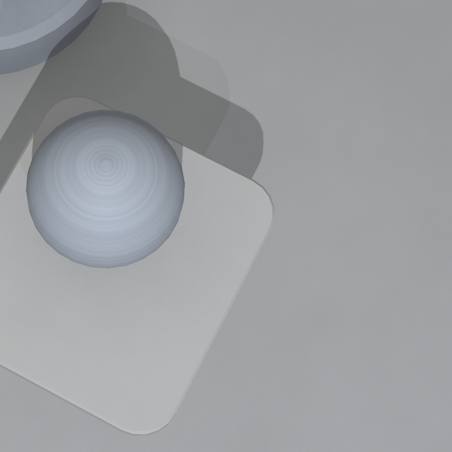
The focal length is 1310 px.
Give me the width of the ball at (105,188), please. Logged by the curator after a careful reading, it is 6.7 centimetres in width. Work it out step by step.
Physical span ~ 6.7 cm (as stated)
No estimate is needed, so the answer is 6.7 cm.
